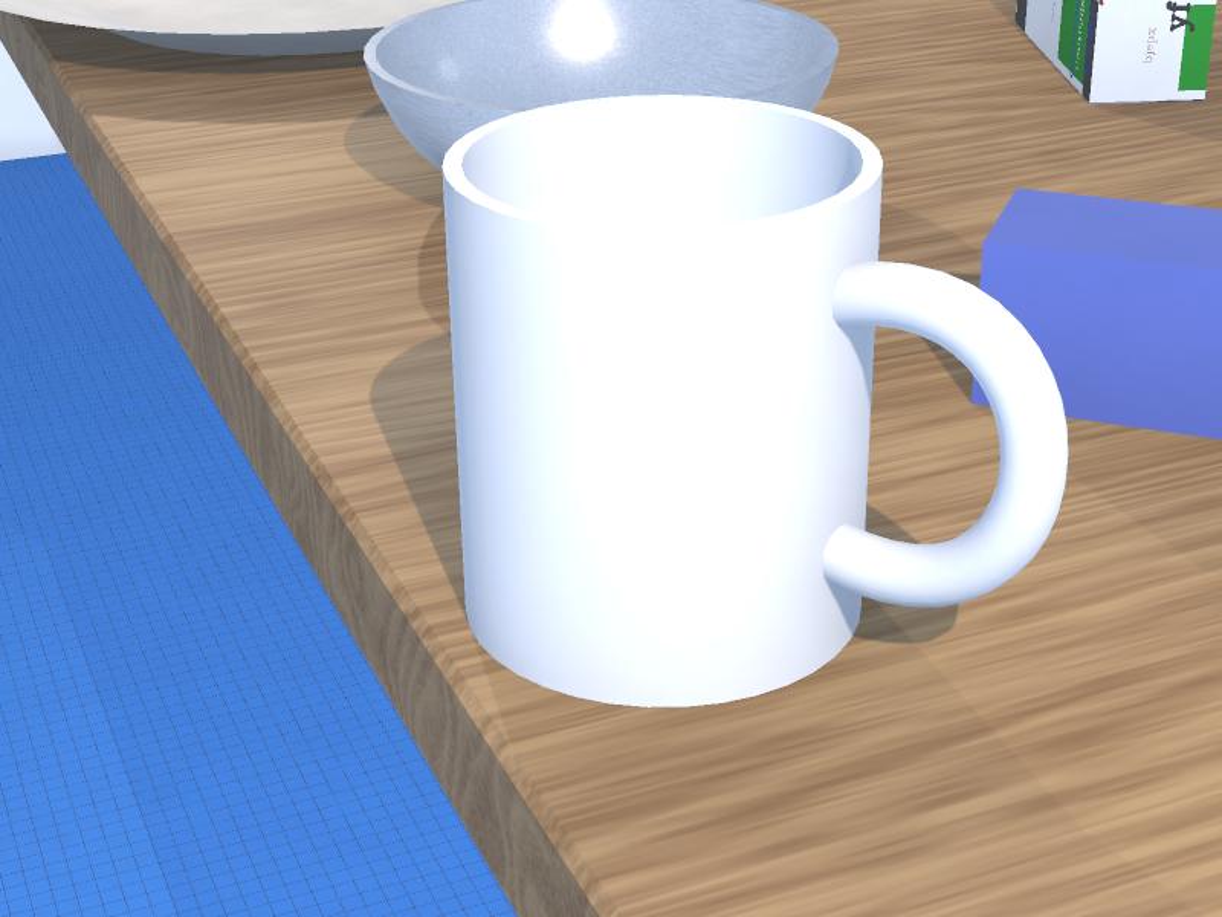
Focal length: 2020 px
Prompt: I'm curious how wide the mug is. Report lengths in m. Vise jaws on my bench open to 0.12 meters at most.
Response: 0.095

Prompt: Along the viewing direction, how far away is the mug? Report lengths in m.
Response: 0.298

